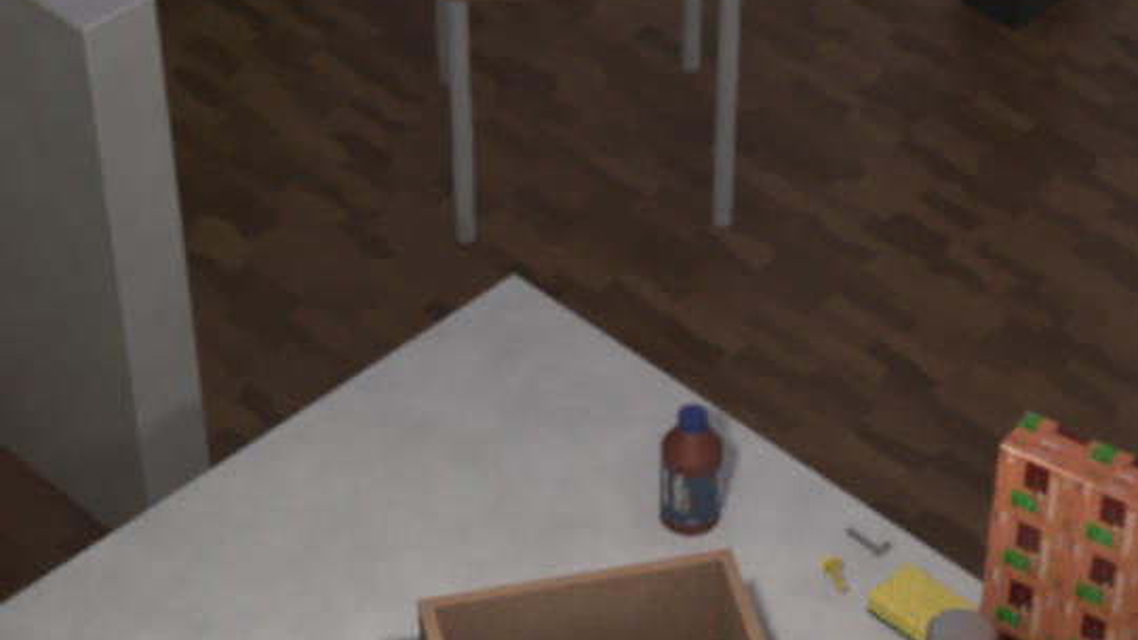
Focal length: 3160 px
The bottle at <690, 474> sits 3.09 metres from the camera.
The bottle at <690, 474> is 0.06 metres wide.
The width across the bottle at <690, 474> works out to 0.06 metres.
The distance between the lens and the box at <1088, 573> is 2.87 metres.
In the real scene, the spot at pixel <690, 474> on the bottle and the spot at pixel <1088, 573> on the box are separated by 0.43 metres, point to point.
